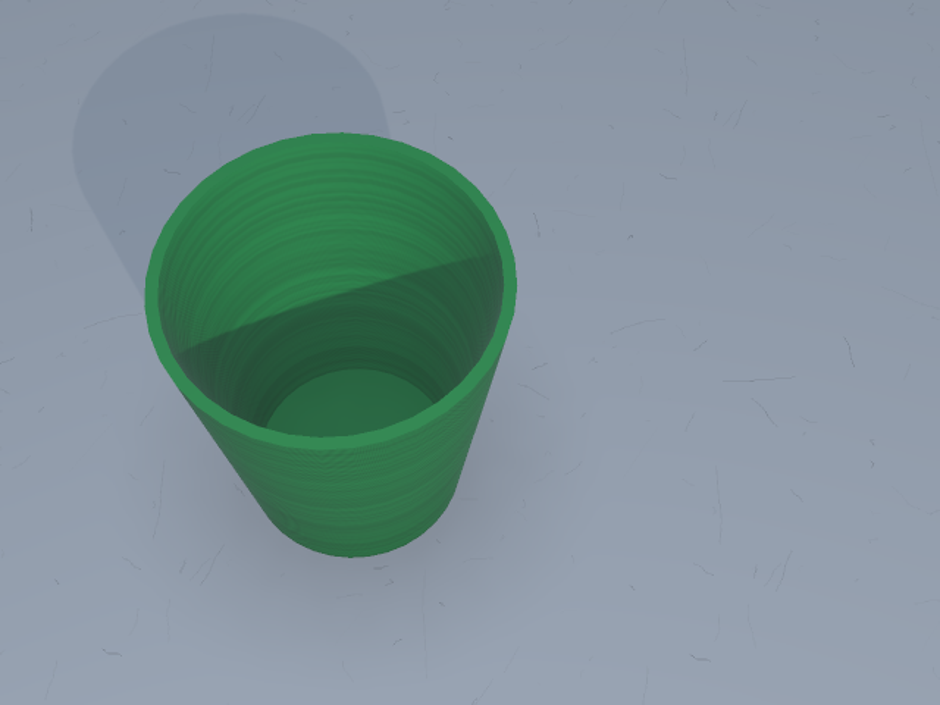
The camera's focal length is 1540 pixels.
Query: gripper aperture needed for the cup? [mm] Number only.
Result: 82
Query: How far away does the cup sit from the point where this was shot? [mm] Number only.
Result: 426
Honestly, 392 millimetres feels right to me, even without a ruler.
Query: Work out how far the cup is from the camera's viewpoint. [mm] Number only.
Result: 426
